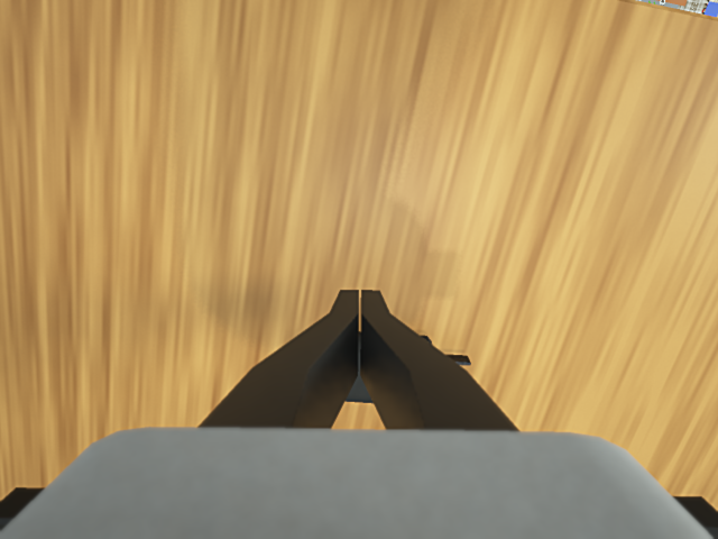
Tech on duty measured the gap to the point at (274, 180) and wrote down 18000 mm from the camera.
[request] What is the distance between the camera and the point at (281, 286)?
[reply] roughly 173 mm
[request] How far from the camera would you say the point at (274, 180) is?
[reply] I think there's been a mix-up: it looks like 161 mm, not 18000 mm.
